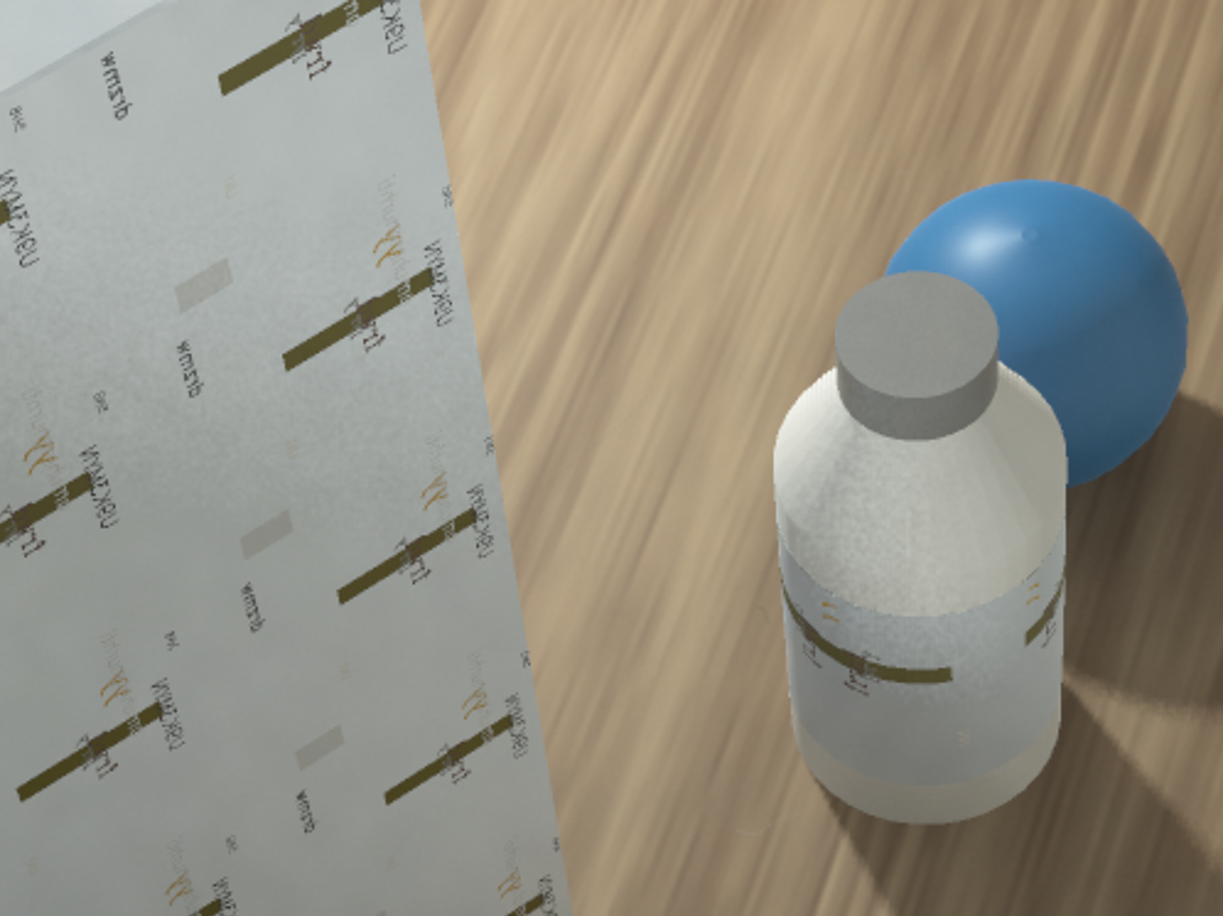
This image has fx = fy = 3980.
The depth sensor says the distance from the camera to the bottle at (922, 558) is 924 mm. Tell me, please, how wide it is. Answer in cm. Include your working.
Depth = 92.4 cm, as given
Opposite edges: (779, 547), (1064, 547)
Span in pixels = 1064 - 779 = 285 px
Real span = depth * span in pixels / focal length = 92.4 * 285 / 3980 = 6.6 cm
